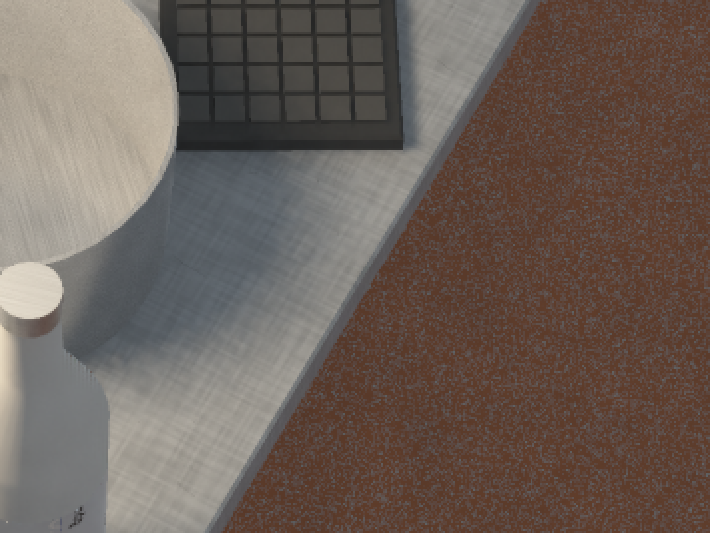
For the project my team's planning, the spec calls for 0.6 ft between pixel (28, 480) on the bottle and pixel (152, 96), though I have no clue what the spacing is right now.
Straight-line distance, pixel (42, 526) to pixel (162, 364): 0.8 ft.
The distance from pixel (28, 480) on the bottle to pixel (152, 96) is 1.1 ft.
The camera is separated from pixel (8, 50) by 7.5 ft.
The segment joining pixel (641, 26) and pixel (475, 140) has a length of 0.6 ft.
